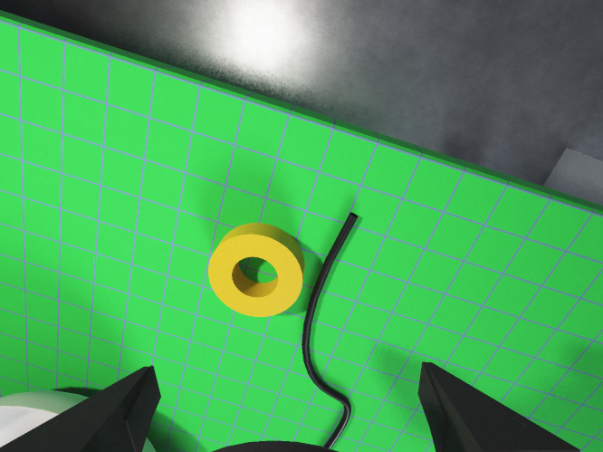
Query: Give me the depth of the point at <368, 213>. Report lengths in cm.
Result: 24.9 cm.
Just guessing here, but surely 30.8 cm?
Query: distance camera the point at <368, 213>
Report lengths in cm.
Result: 24.9 cm.
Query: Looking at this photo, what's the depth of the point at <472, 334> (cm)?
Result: 27.9 cm.
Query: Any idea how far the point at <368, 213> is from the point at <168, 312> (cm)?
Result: 17.5 cm.
